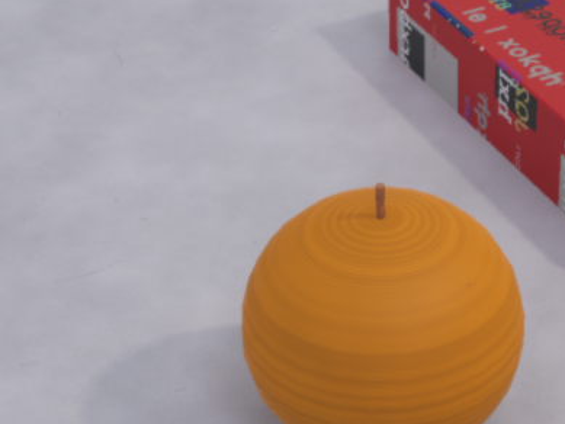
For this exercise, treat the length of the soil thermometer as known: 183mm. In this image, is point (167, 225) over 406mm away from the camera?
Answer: yes
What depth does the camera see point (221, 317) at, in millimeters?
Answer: 605mm
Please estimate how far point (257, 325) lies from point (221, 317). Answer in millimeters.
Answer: 87mm
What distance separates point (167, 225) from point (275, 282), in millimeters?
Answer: 138mm
